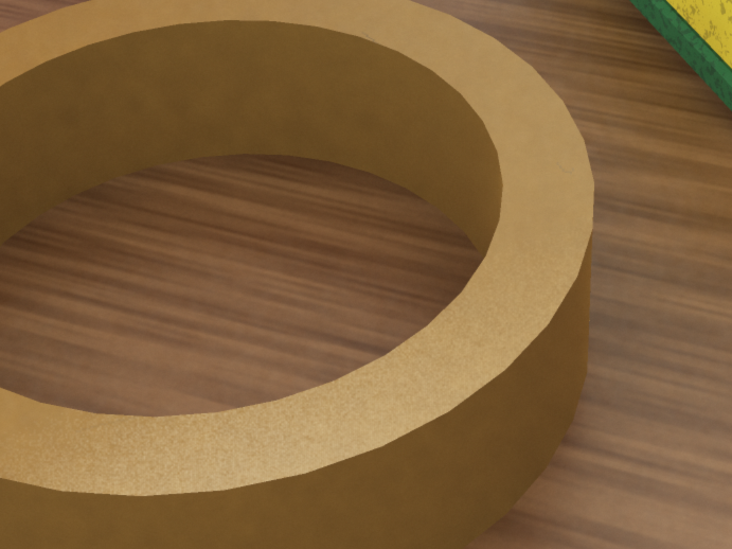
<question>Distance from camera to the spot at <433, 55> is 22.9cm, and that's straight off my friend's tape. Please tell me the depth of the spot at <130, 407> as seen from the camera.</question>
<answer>21.7cm</answer>
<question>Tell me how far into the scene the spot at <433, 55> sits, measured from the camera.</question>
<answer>22.9cm</answer>
